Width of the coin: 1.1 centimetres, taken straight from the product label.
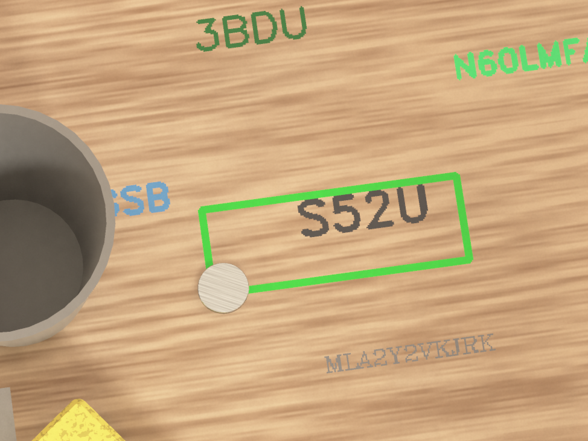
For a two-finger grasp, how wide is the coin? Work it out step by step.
Real span = 1.1 cm (your figure)
No estimate is needed, so the answer is 1.1 cm.
